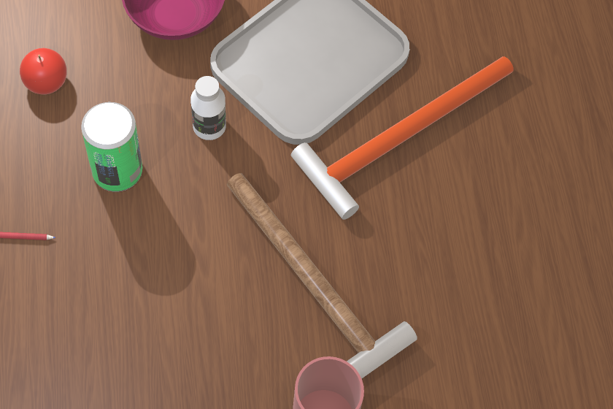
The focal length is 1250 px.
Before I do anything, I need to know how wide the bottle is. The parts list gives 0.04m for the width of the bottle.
It's 0.04m, as stated.

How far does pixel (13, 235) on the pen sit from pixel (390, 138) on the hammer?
It comes to 0.47m.

